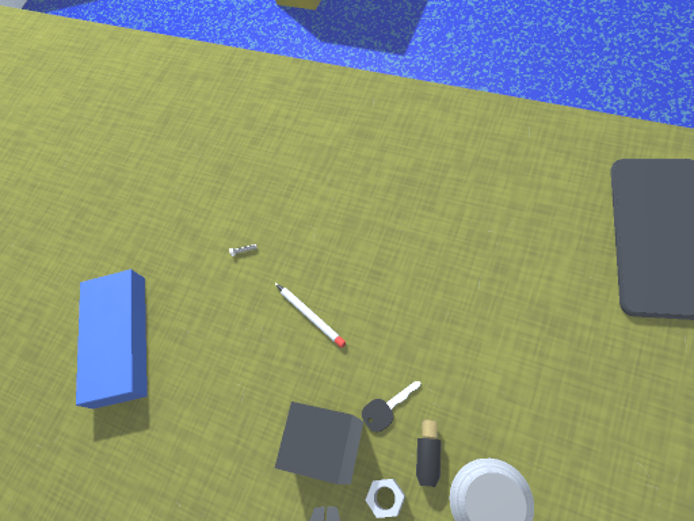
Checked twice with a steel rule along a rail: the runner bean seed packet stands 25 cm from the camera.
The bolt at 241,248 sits 51.4 cm from the camera.
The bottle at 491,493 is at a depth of 26.9 cm.
